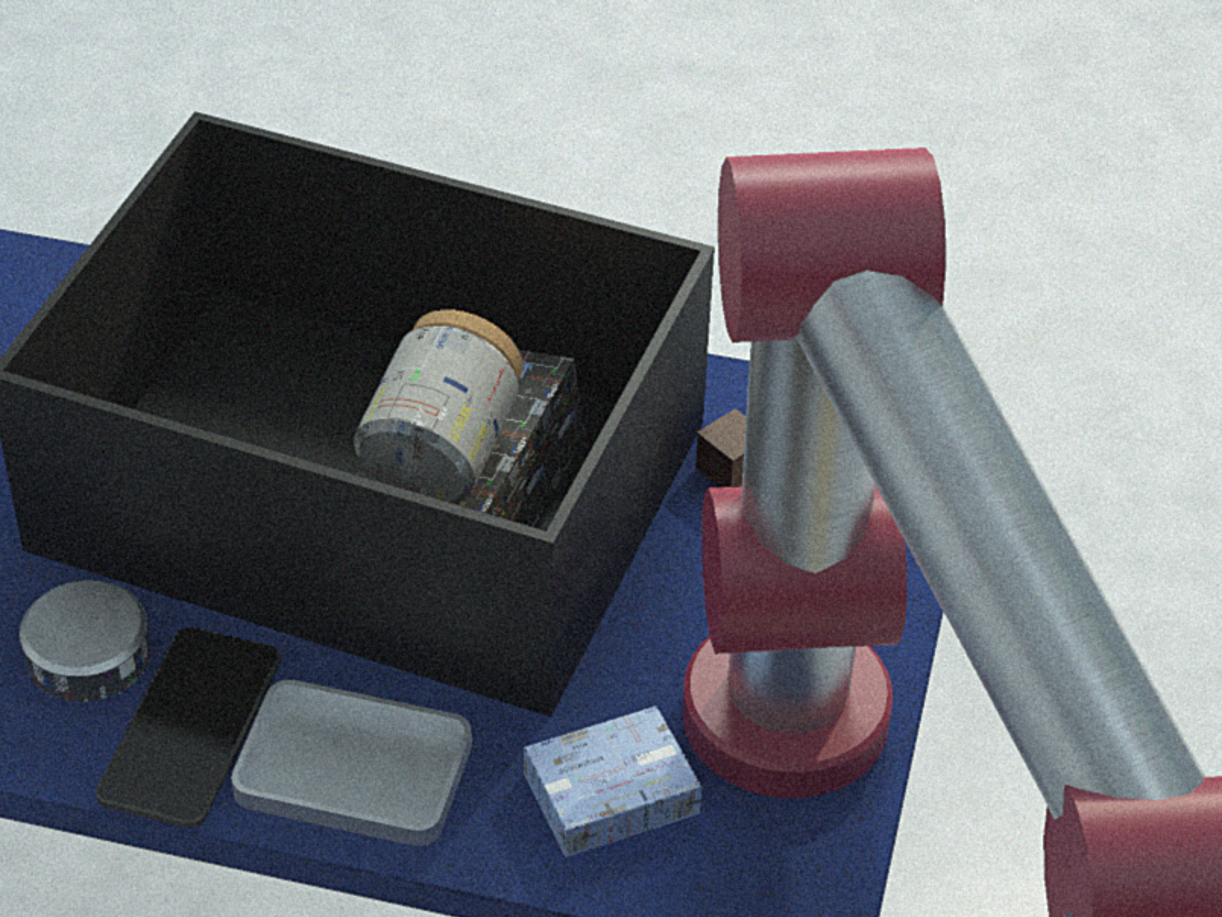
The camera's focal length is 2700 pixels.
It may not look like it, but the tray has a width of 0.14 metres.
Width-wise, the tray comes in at 0.14 metres.
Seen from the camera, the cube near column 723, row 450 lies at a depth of 1.85 metres.
